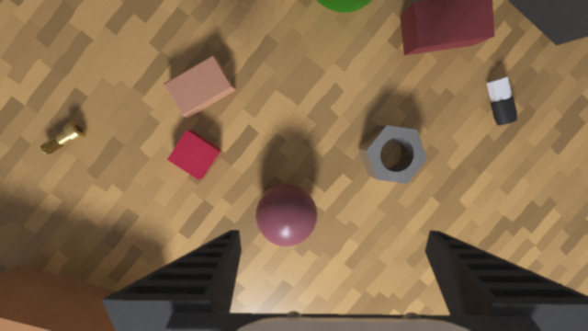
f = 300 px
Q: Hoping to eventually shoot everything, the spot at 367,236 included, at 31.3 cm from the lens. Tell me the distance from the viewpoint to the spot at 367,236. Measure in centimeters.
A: approx. 23.5 cm
